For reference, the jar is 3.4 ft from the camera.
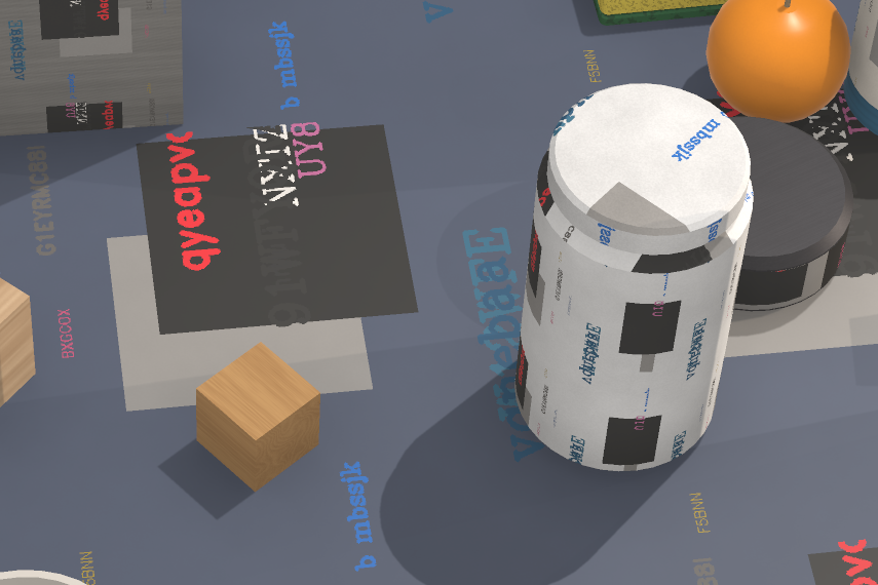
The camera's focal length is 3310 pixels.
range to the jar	3.4 ft.
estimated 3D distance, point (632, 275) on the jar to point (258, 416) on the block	0.5 ft.
